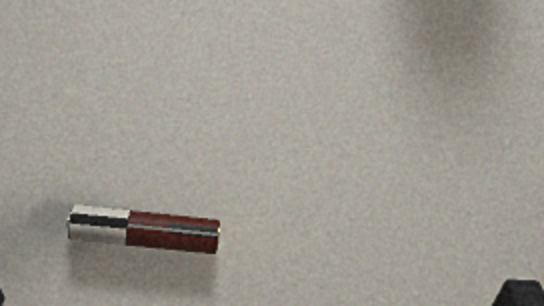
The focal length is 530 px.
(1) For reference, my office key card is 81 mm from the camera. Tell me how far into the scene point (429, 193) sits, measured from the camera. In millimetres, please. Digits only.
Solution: 177
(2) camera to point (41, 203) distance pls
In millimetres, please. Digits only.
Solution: 157
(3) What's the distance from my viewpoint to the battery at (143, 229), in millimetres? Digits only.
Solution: 152
